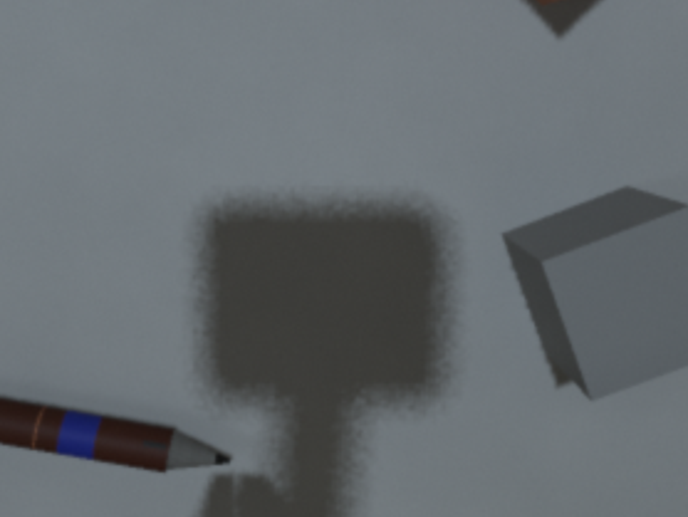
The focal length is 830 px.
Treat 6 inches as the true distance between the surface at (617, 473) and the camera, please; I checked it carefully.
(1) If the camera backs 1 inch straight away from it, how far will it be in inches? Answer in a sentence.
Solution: Going by the figure you gave, it's 7 inches.
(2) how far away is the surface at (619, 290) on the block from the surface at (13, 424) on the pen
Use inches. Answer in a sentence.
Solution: Measured in 3D, the distance from the surface at (13, 424) on the pen to the surface at (619, 290) on the block is 3.8 inches.
